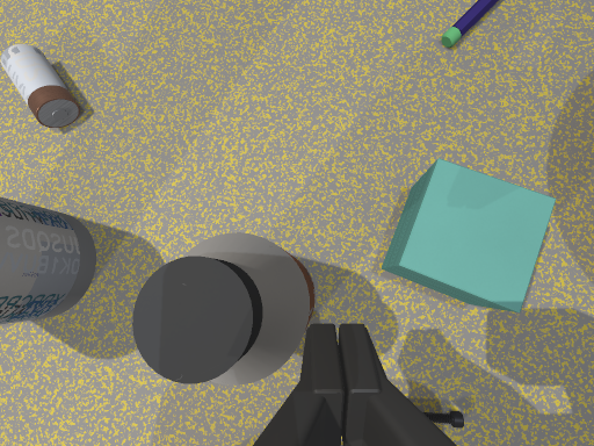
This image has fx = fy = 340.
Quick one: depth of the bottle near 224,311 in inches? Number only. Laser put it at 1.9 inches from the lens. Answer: 1.9
